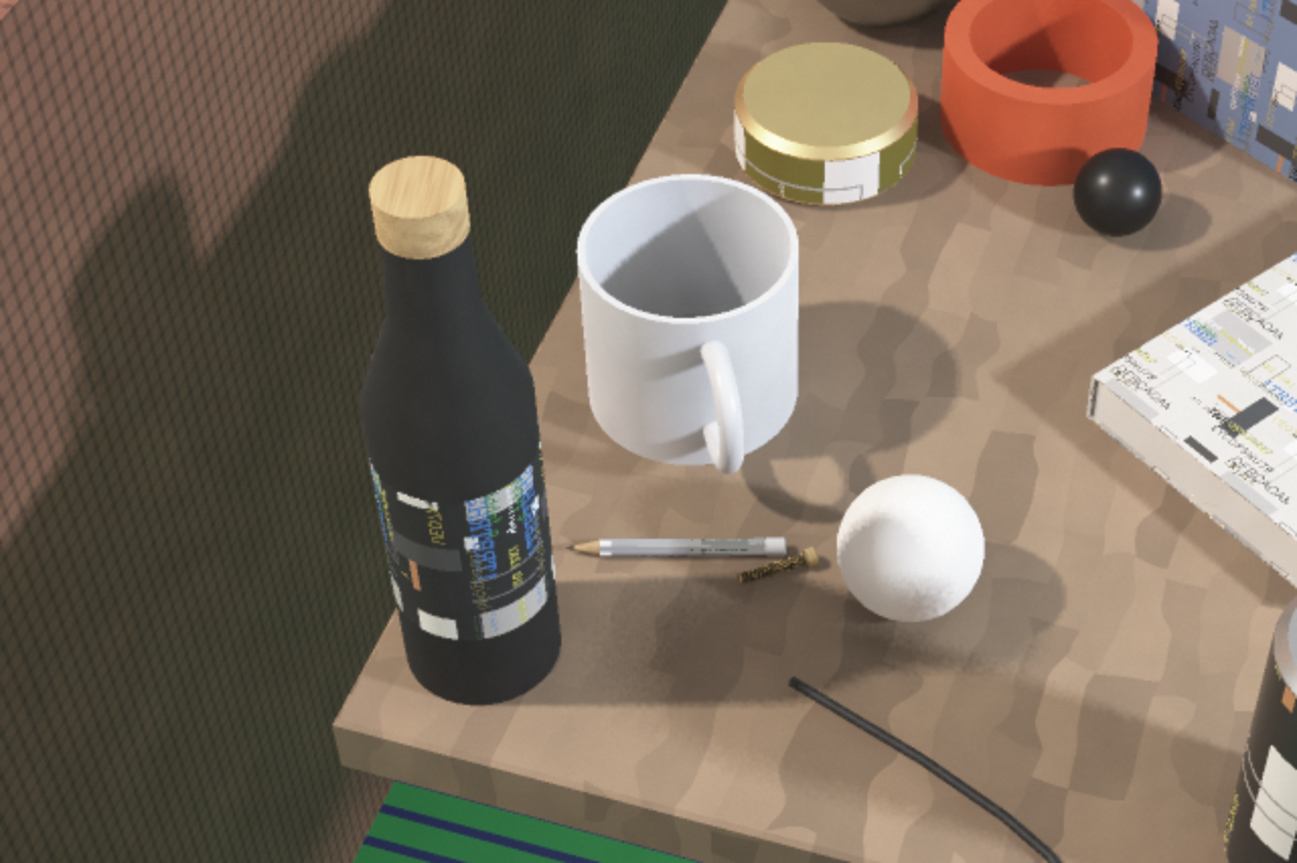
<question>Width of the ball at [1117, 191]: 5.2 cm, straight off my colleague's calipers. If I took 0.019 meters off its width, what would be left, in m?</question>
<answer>0.033 meters.</answer>
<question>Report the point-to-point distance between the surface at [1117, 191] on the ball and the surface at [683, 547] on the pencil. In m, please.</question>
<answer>0.352 meters.</answer>
